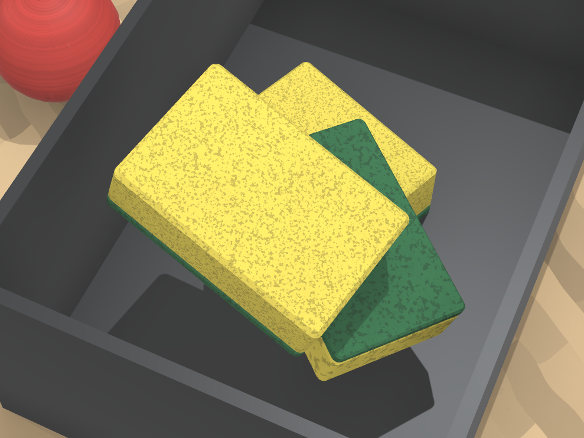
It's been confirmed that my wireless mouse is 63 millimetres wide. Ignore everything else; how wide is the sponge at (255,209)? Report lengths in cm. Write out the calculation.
Depth ≈ 50.0 cm
Edges: (153, 127), (356, 290)
Apparent size = √((356 − 153)² + (290 − 127)²) = 260 px
Focal length ≈ 1260 px
True size = depth × apparent size ÷ focal length = 50.0 × 260 ÷ 1260 = 10.3 cm
